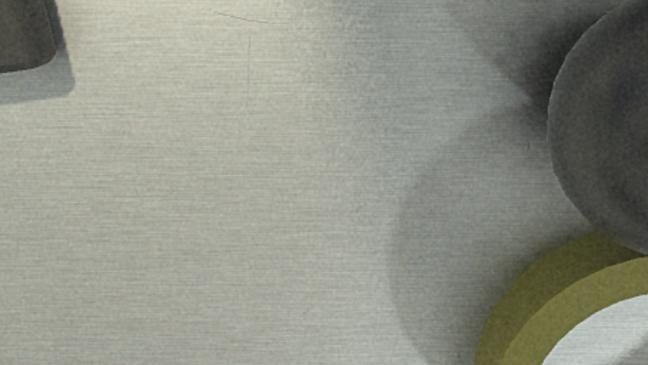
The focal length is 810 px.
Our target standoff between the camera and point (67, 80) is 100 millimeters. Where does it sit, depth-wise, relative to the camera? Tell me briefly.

The distance between the lens and point (67, 80) is 227 millimeters.

